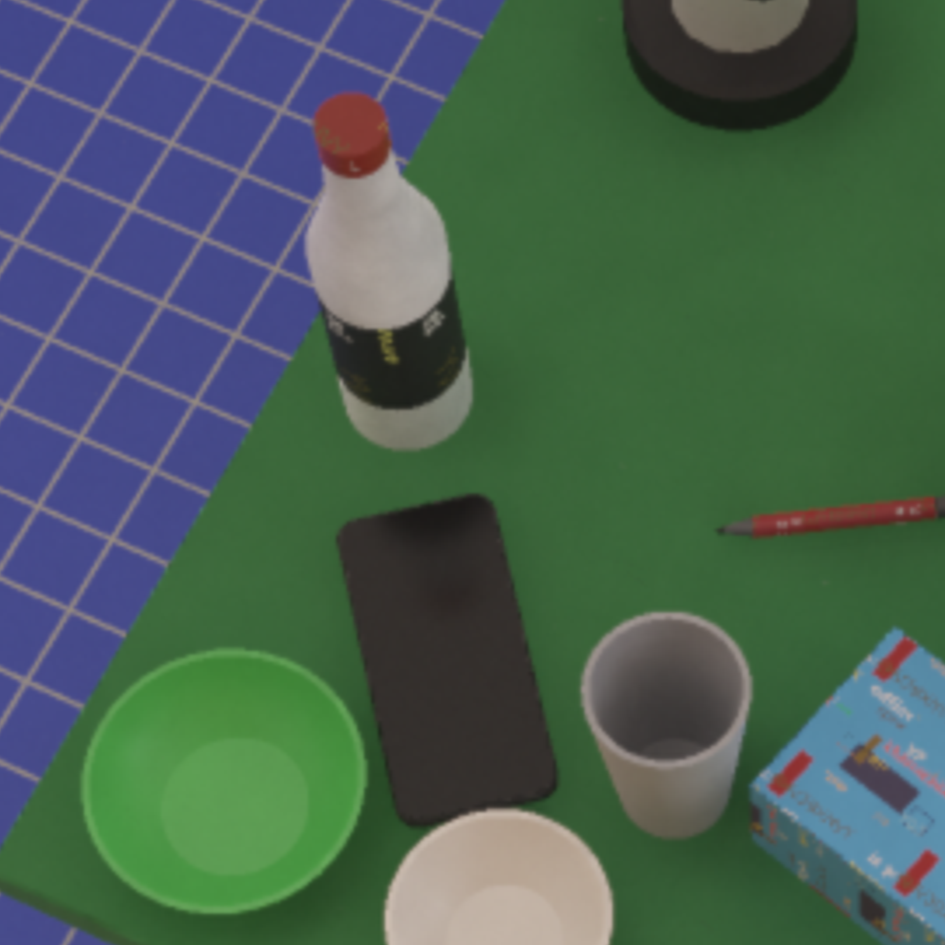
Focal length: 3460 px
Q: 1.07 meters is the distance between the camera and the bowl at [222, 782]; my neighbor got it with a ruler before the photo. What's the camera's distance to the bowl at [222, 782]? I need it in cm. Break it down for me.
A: Depth = 107.0 cm (from the question)
There's nothing to calculate: the depth is 107.0 cm.
